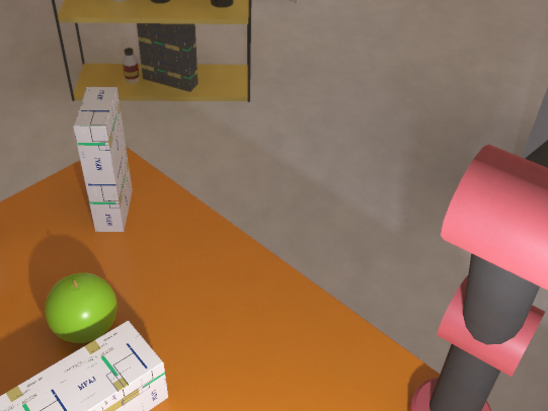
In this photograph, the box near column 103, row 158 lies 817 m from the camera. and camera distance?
Roughly 817 mm. The 817 m figure must have the wrong number or unit.

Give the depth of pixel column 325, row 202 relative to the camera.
Its depth is about 1880 mm.

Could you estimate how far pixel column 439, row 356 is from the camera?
Estimated at 1516 mm.

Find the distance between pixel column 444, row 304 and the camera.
Roughly 1628 mm.

